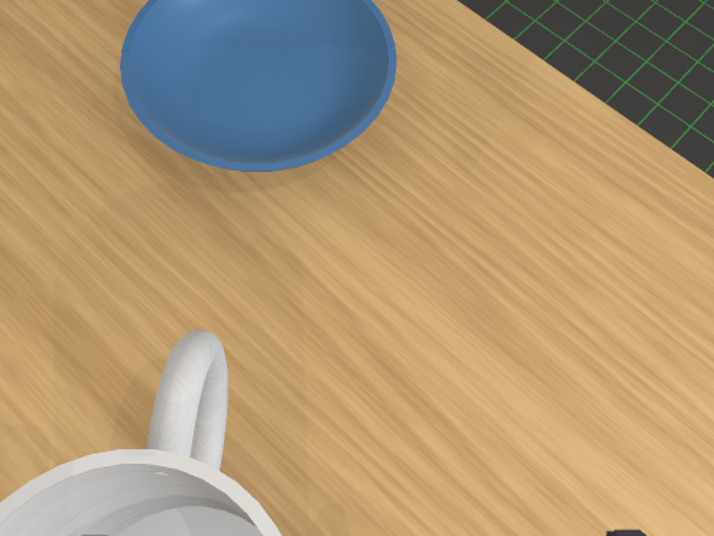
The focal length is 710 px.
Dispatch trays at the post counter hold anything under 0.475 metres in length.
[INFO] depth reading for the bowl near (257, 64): 0.283 metres
